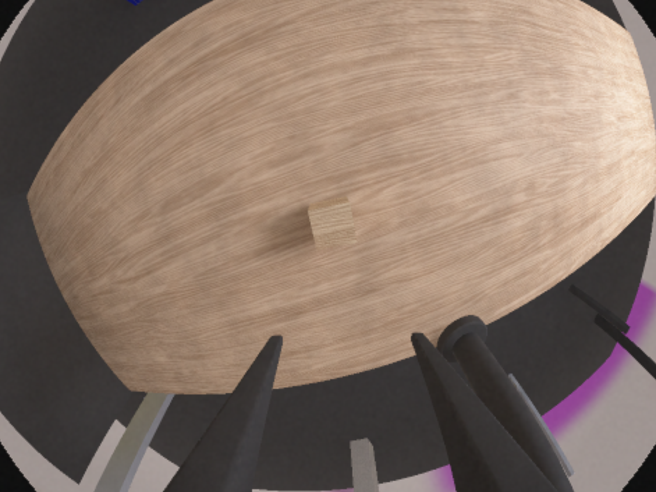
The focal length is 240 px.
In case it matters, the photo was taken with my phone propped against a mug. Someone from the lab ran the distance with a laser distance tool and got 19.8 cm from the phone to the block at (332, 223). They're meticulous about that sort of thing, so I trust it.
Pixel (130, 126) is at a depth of 19 cm.
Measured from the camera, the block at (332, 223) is 19.8 cm away.
